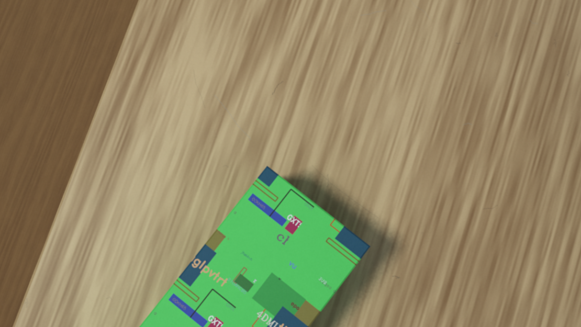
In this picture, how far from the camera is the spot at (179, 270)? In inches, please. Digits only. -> 16.8
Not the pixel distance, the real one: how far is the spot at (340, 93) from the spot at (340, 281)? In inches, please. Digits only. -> 5.5
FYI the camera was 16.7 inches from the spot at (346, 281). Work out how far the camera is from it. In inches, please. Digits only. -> 16.7
